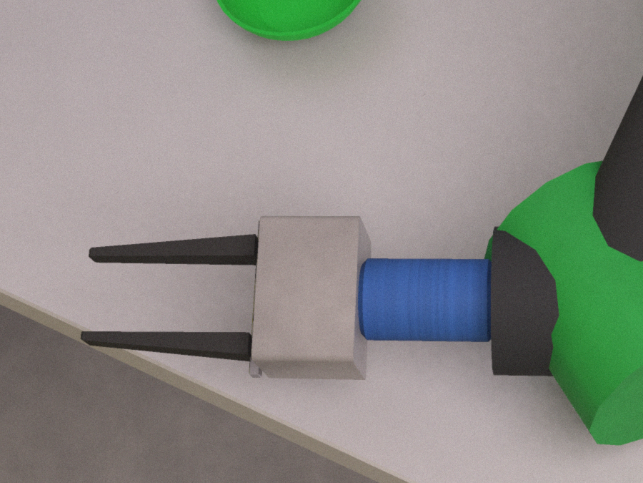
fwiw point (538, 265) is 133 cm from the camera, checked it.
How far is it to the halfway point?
66.5 cm.

